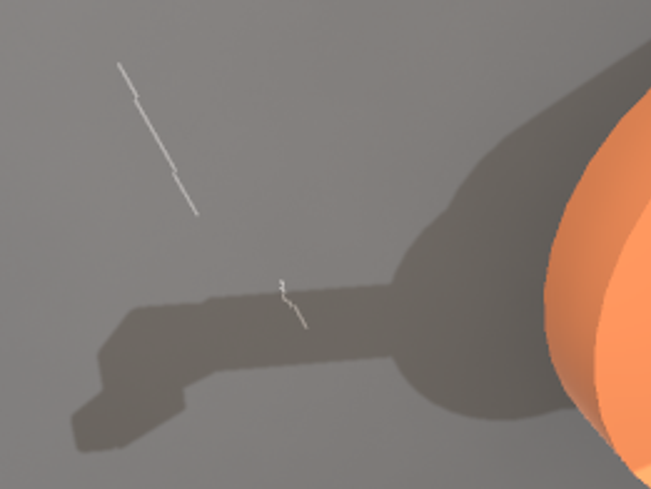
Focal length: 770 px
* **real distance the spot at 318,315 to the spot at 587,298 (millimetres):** 55
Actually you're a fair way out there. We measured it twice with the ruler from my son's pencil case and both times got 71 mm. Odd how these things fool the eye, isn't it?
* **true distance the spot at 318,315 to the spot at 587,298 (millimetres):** 71
